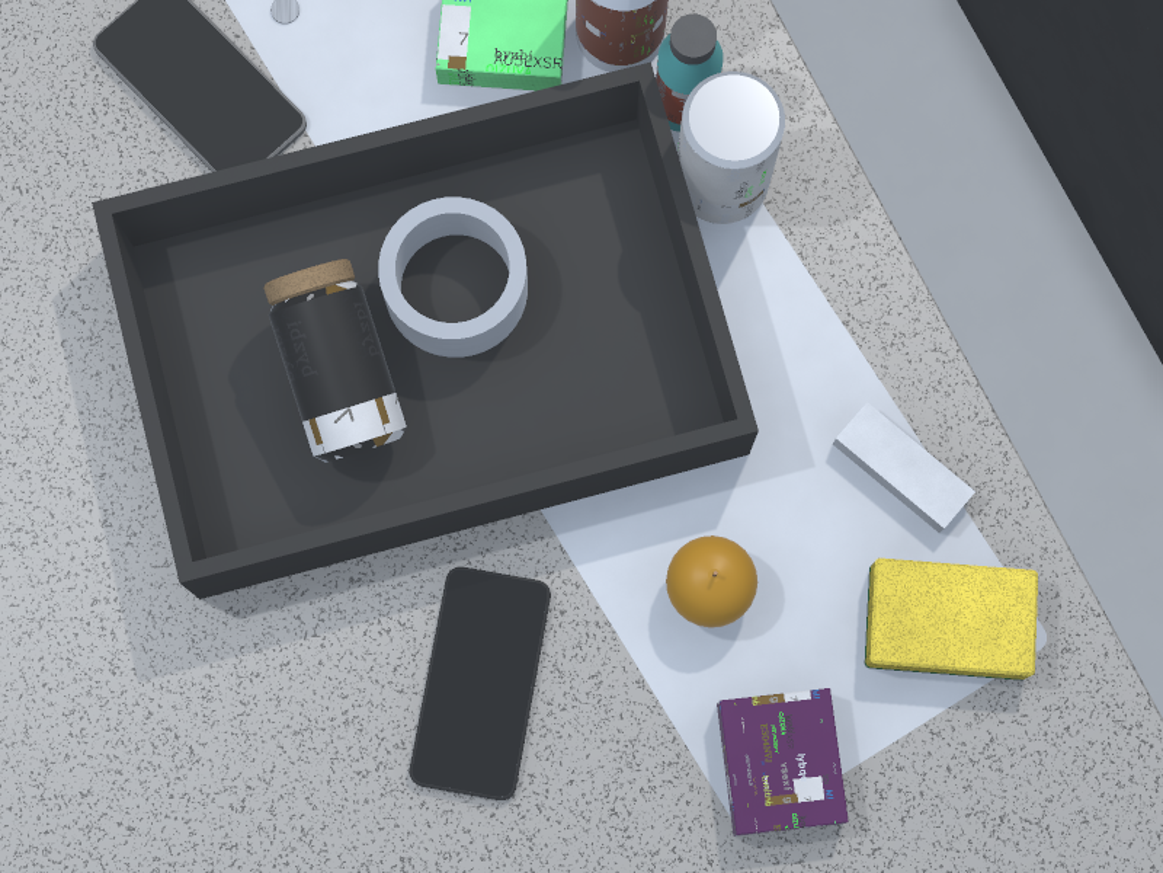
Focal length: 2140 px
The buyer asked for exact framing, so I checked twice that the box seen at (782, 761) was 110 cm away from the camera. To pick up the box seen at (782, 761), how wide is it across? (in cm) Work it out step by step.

Depth: about 110.0 cm (as stated)
Edge pixels: (726, 769), (837, 755)
Apparent size = sqrt((837 - 726)^2 + (769 - 755)^2) = 112 px
Real size = depth * apparent size / focal length = 110.0 * 112 / 2140 = 5.8 cm
